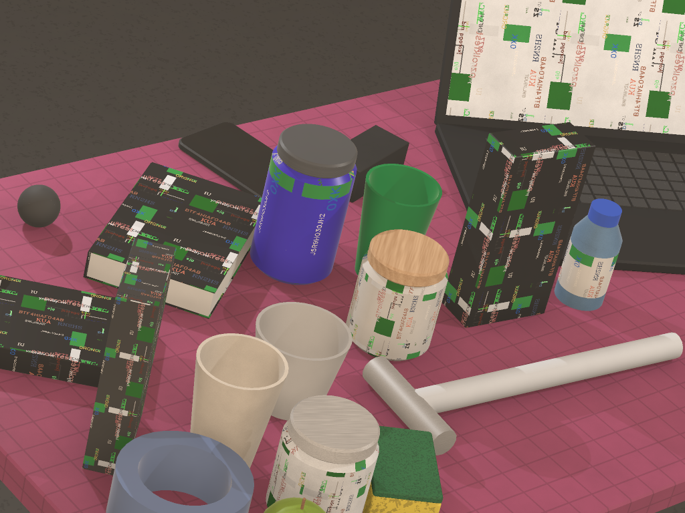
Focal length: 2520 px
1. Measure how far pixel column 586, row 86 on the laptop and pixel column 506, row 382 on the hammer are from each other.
52 cm.
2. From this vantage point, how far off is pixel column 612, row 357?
232 cm.
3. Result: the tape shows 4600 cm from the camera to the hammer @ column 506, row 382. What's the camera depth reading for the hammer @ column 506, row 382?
Roughly 225 cm. The 4600 cm figure must have the wrong number or unit.
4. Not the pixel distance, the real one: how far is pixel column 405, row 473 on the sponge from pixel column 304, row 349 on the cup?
18 cm.
